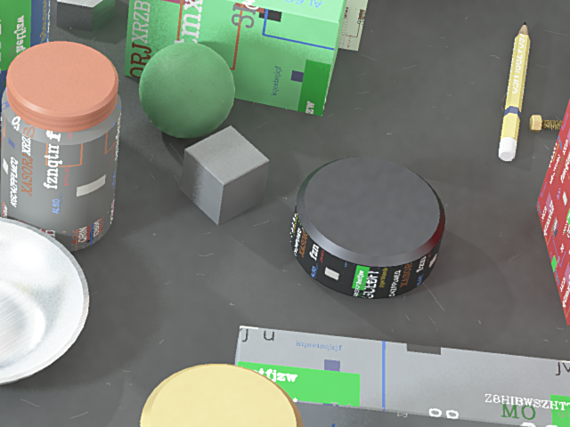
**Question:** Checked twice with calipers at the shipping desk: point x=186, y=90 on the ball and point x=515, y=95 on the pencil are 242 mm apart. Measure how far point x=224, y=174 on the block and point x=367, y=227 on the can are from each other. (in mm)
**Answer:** 95 mm

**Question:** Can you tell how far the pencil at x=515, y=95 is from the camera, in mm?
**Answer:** 1281 mm

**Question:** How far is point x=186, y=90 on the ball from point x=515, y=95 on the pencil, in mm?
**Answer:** 242 mm

